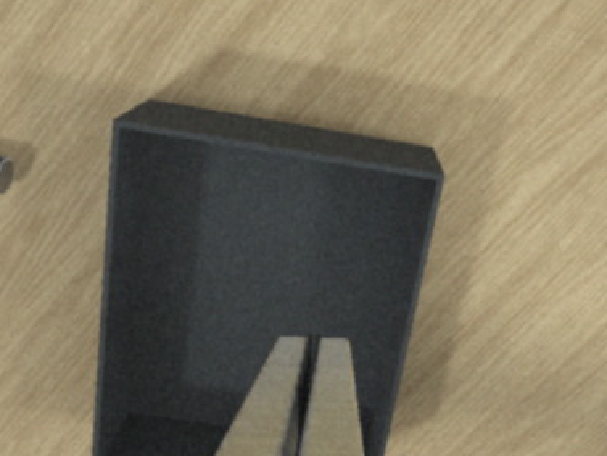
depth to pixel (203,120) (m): 0.319
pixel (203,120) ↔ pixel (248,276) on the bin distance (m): 0.092
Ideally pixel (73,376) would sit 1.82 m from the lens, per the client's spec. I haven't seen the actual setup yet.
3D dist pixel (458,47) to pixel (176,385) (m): 0.238
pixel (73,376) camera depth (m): 0.402
